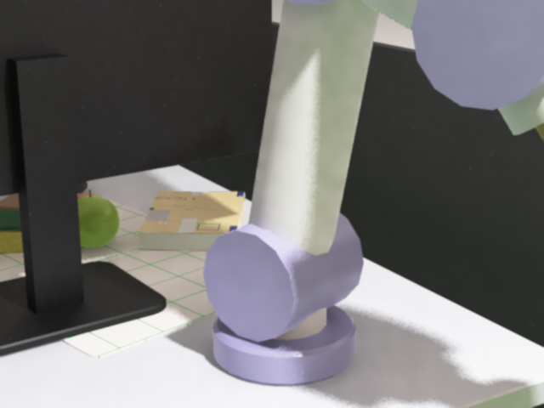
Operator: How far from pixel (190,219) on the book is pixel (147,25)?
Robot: 32.1 cm
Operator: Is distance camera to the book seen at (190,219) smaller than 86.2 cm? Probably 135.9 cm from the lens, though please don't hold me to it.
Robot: no
